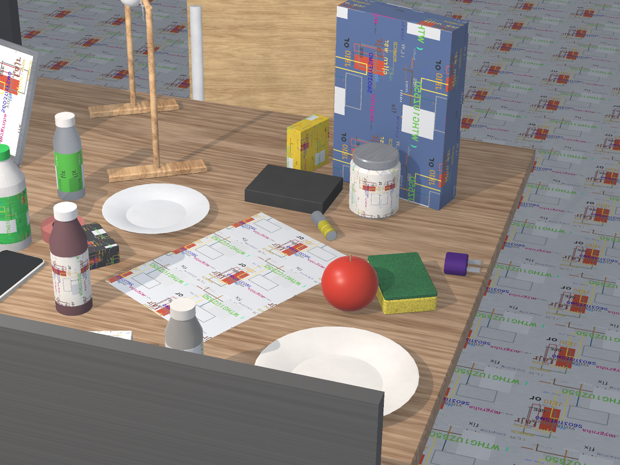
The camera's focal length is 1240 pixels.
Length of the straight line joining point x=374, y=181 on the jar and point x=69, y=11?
roughly 3.72 meters
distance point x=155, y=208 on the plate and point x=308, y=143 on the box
It comes to 0.28 meters.
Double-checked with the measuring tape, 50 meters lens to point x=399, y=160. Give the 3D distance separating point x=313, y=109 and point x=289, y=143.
That's roughly 1.04 meters.
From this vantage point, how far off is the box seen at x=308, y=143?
Depth: 2.01 meters.
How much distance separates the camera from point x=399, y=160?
That 50 meters doesn't fit this picture. I'd estimate 1.93 meters.
